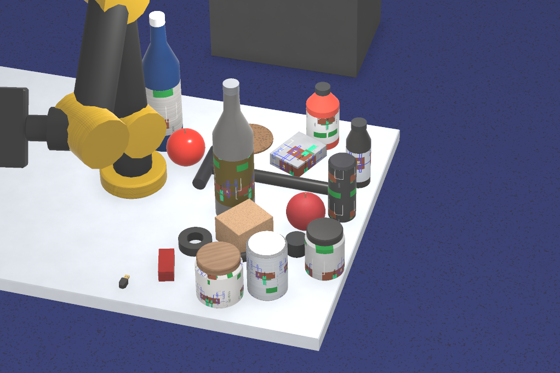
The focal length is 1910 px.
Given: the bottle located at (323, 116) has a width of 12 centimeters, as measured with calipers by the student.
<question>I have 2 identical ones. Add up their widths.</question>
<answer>24 centimeters</answer>
